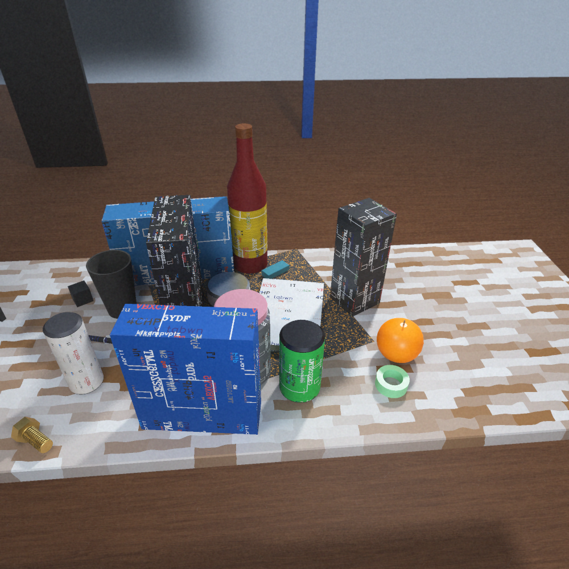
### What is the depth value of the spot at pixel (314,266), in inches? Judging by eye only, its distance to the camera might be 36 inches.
38.2 inches

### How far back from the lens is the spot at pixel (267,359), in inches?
27.1 inches

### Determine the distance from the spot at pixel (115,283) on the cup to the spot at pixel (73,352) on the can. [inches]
6.6 inches

